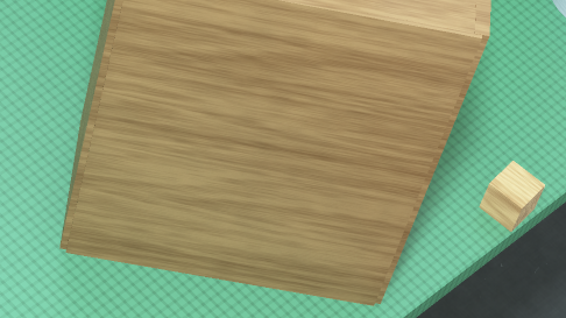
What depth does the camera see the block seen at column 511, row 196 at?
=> 2.49 meters.
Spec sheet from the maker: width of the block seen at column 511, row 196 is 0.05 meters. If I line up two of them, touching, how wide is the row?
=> 0.1 meters.
